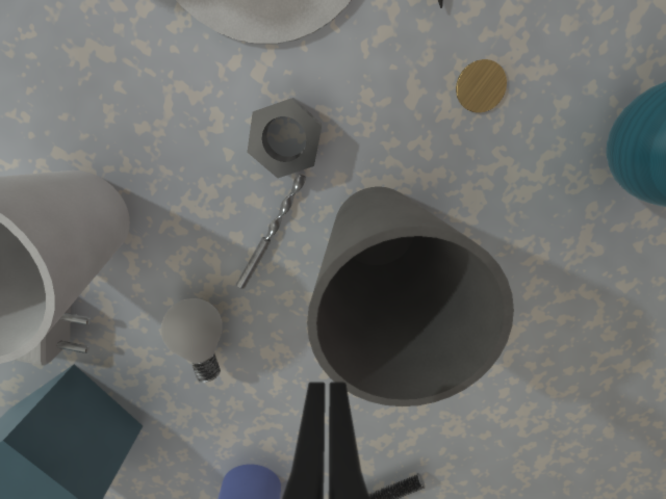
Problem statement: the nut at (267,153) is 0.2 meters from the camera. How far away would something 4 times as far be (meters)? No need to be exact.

Going by the figure you gave, it's 0.8 meters.

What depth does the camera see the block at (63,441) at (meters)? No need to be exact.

The depth is 0.23 meters.

